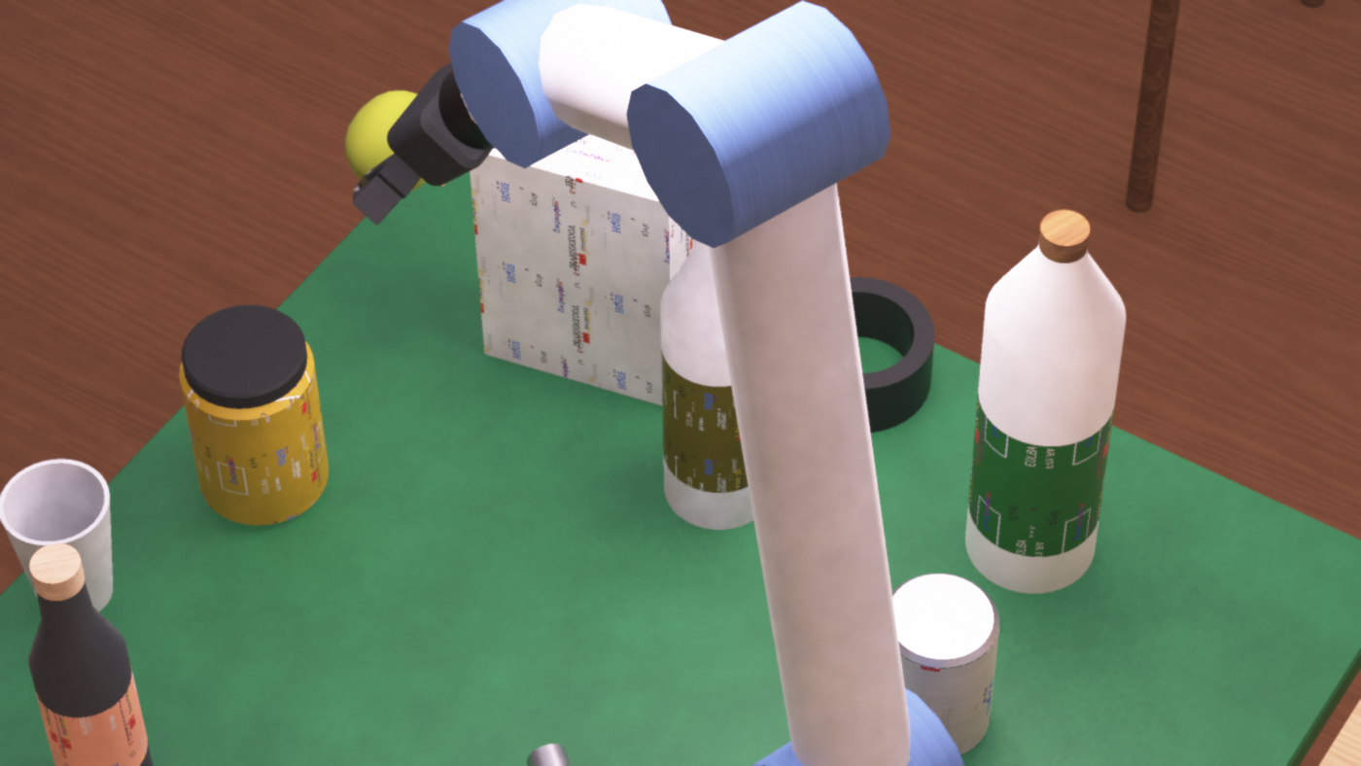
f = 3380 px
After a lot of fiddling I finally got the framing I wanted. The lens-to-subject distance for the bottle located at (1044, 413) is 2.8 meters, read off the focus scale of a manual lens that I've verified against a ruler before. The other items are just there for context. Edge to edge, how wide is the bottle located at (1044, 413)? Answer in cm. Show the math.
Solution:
Depth ≈ 280.0 cm (as stated)
Opposite edges: (978, 393), (1113, 410)
Apparent size = √((1113 - 978)² + (410 - 393)²) = 136 px
Physical size = depth × apparent size / focal length = 280.0 × 136 / 3380 = 11.3 cm
